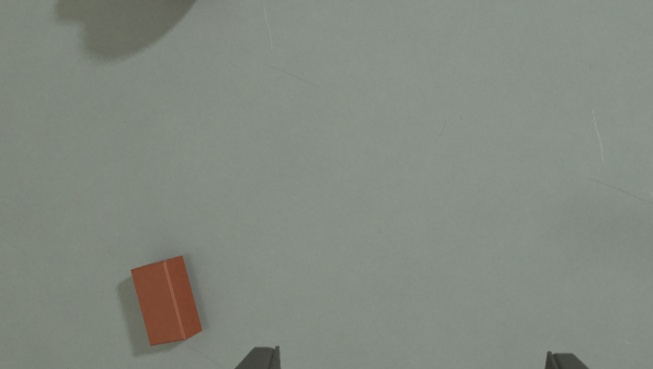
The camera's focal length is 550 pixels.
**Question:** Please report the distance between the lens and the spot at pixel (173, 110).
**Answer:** Approximately 14.2 in.

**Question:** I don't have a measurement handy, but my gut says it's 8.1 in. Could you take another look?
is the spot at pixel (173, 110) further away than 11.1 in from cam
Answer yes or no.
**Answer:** Yes.

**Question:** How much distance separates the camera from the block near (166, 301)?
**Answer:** Approximately 14 in.

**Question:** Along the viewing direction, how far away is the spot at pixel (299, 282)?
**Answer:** Approximately 13.2 in.

